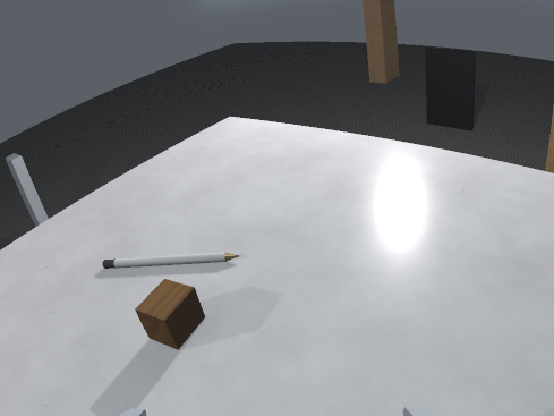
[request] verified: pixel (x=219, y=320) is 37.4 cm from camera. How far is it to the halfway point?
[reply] 18.7 cm.
